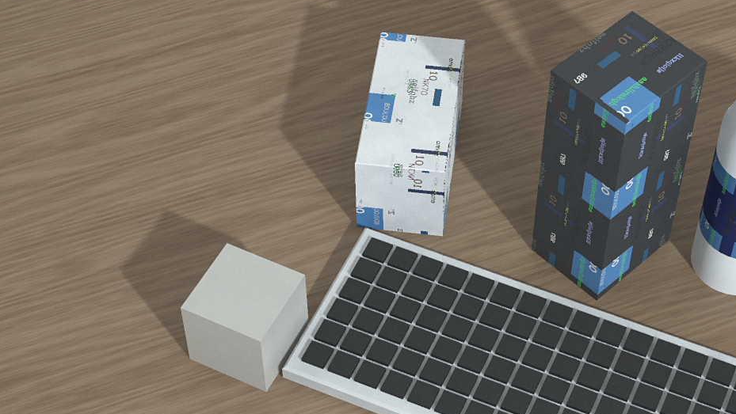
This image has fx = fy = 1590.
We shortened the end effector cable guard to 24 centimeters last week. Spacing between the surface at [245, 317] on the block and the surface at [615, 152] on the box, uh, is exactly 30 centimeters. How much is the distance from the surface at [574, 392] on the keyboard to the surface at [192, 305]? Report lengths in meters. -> ~0.297 m
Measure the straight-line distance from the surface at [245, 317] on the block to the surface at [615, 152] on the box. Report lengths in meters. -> 0.3 m
